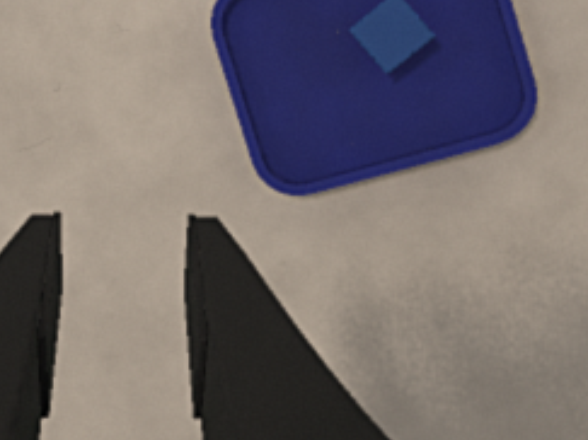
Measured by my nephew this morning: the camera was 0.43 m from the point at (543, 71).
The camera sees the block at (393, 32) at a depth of 0.403 m.
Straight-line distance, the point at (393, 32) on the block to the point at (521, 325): 0.155 m.
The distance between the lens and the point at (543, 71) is 0.43 m.
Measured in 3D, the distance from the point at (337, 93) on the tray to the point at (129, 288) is 0.149 m.
